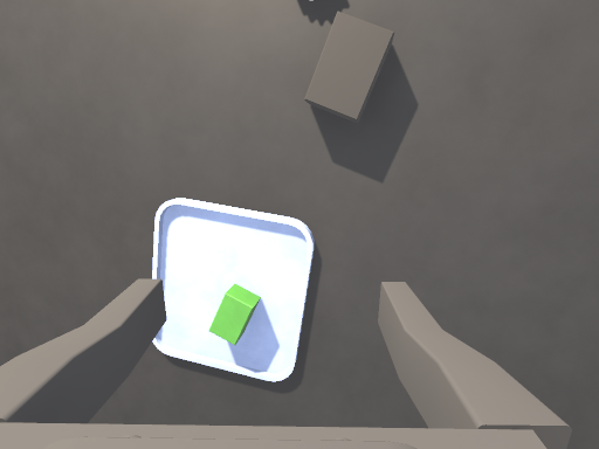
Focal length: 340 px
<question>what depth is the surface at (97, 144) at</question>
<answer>About 420 mm.</answer>
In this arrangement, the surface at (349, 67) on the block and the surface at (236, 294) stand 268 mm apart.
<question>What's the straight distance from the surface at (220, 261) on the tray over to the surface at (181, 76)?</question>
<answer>Straight line: 215 mm.</answer>
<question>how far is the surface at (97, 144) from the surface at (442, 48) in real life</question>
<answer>Straight line: 401 mm.</answer>
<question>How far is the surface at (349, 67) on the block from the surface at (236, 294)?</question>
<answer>Based on your figure, 268 mm.</answer>
